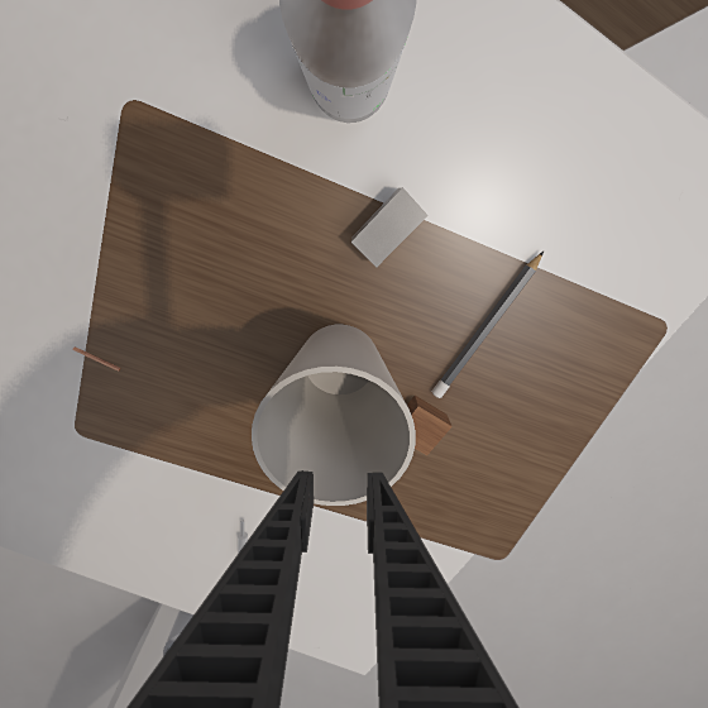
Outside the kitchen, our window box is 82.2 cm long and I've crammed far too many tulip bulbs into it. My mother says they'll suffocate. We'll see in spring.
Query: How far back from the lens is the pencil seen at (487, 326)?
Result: 29.3 cm.
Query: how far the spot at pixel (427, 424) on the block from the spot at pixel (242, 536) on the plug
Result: 20.7 cm.
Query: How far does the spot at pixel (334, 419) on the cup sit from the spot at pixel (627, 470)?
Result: 133 cm.
